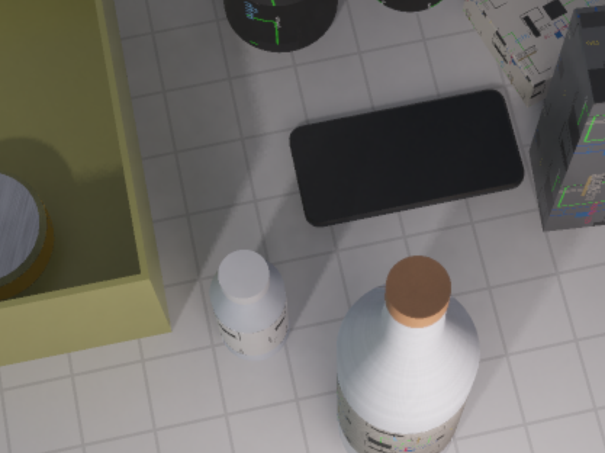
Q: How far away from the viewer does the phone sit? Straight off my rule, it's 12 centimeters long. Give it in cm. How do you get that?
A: Physical size = 12.0 cm (as stated)
Opposite edges: (297, 179), (514, 135)
Size in the image = √((514 - 297)² + (179 - 135)²) = 221 px
Focal length ≈ 1470 px
Depth = focal length · physical size / size in the image = 1470 · 12.0 / 221 = 79.8 cm
